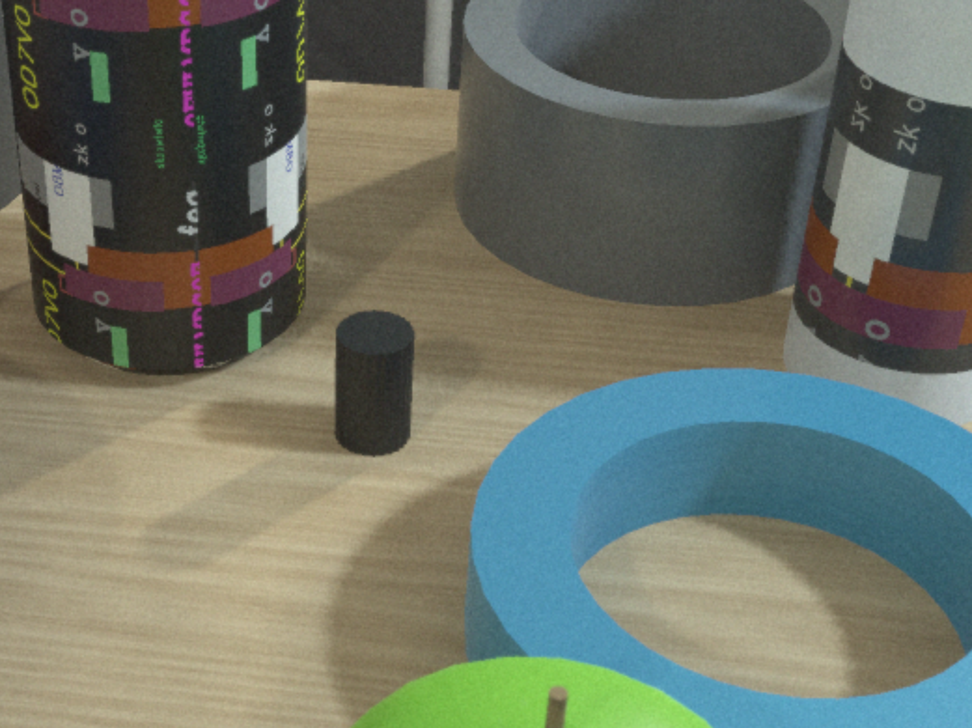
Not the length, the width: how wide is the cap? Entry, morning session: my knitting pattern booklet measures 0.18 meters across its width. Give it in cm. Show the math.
Distance from the camera: about 39.2 cm
Endpoints: (337, 382), (411, 384)
Apparent size = sqrt((411 - 337)^2 + (384 - 382)^2) = 74 px
Focal length: about 1870 px
Physical size = distance from the camera * apparent size / focal length = 39.2 * 74 / 1870 = 1.6 cm
